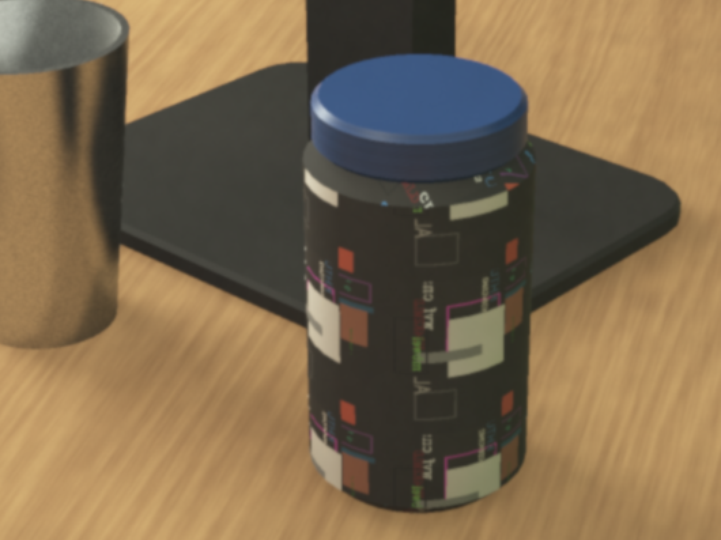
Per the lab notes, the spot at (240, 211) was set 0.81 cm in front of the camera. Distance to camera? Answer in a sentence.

About 0.809 m, going by the photo. Is 0.81 cm a typo?

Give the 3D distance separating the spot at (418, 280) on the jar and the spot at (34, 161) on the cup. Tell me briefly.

Looks like 0.16 m.

